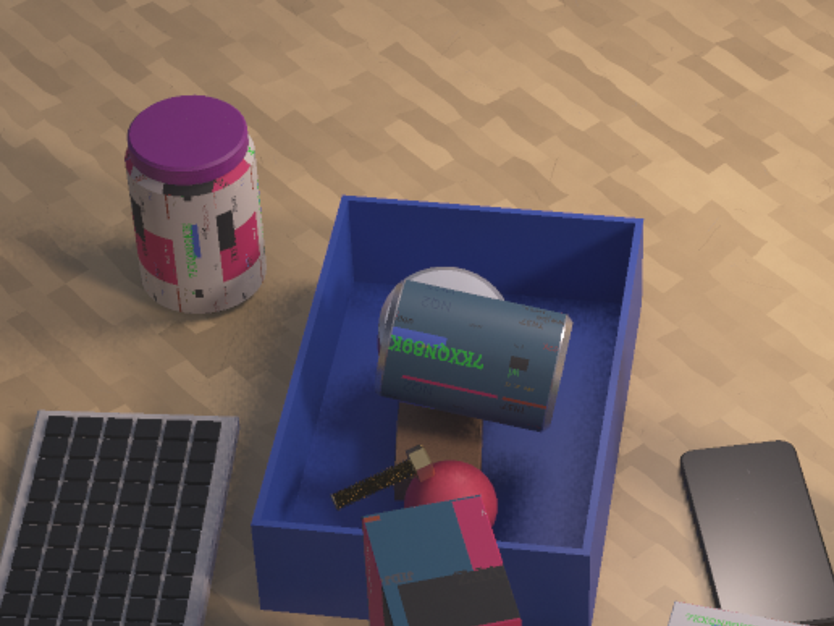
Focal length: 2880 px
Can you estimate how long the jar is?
0.15 metres
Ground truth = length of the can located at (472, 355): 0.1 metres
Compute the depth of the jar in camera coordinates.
1.69 metres
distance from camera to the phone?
1.61 metres
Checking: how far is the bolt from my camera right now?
1.58 metres
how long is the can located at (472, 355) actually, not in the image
0.1 metres
